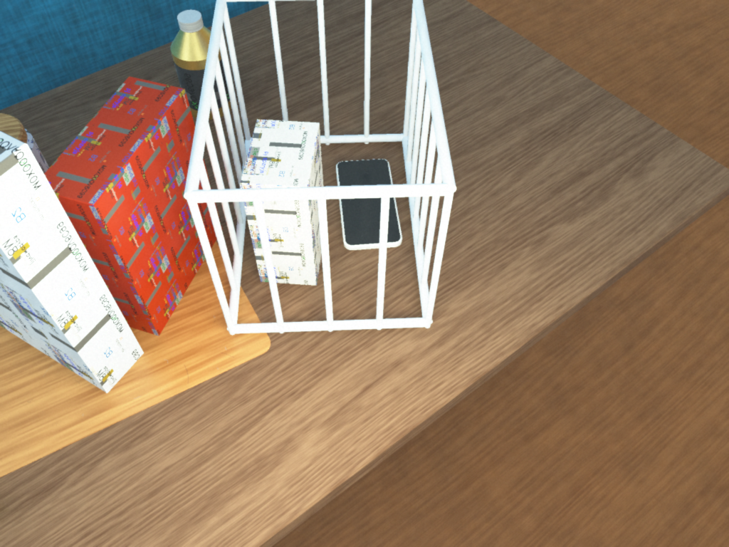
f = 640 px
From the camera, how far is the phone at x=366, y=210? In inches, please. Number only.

30.7

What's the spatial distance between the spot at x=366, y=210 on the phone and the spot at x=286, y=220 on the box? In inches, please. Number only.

6.6

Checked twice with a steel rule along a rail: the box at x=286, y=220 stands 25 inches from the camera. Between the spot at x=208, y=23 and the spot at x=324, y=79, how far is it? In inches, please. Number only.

18.7

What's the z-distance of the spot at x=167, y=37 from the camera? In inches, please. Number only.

43.3

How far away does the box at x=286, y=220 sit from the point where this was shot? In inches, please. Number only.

25

